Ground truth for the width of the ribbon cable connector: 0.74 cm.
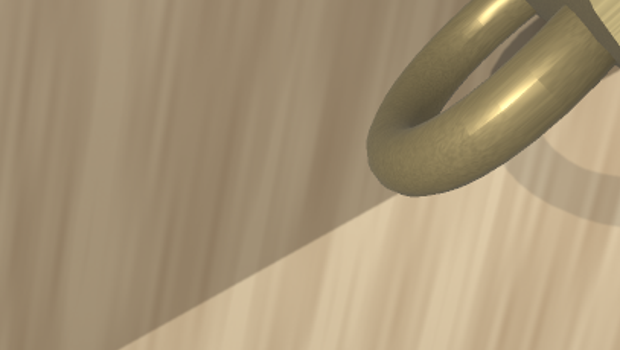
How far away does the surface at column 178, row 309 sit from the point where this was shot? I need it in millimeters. 223 mm
